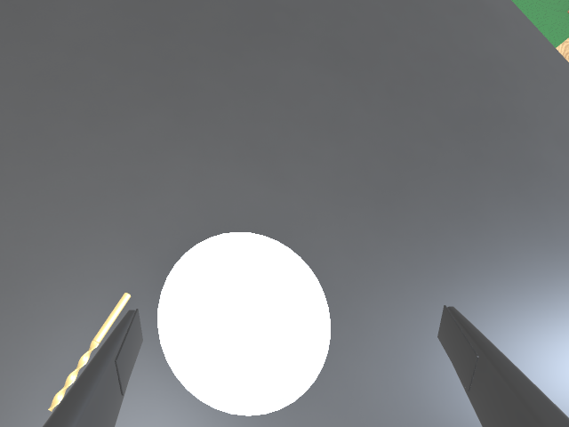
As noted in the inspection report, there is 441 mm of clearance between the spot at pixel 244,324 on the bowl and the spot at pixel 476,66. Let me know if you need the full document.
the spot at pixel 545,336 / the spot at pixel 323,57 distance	332 mm
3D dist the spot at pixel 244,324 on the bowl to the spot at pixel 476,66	441 mm
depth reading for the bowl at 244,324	287 mm
